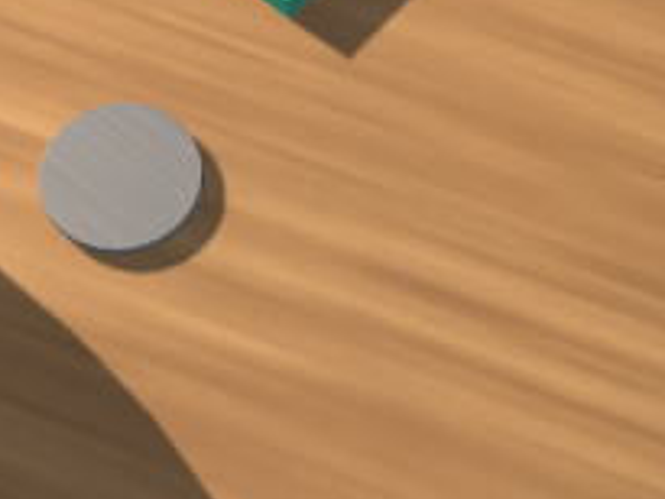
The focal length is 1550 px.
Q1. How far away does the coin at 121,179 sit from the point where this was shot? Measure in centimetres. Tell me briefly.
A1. 22.7 centimeters from the camera.

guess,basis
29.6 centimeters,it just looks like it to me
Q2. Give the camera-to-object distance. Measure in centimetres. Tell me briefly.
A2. 22.7 centimeters from the camera.

